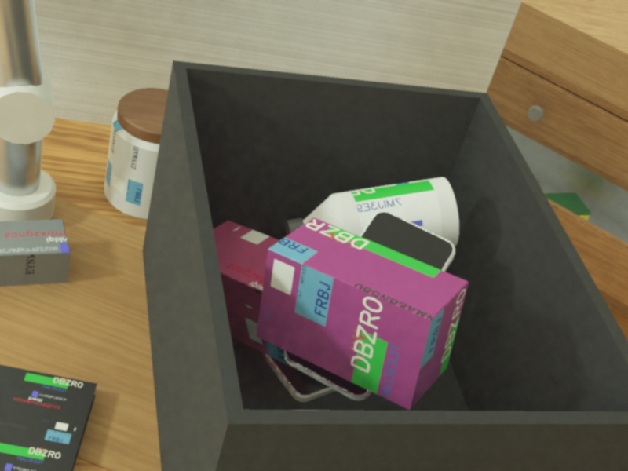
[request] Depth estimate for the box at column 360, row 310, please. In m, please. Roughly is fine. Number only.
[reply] 0.7
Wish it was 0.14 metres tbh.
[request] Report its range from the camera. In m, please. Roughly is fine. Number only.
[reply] 0.7
